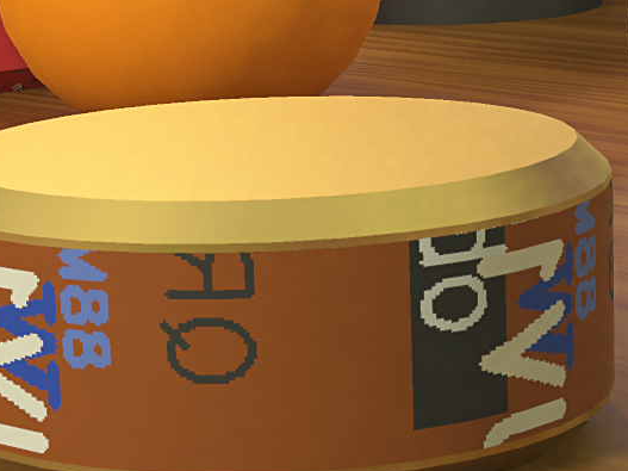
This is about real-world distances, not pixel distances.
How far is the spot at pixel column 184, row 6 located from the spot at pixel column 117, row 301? about 23 centimeters
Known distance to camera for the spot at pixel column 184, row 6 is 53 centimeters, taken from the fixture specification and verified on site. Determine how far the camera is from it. 53 centimeters
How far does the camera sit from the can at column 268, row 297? about 31 centimeters
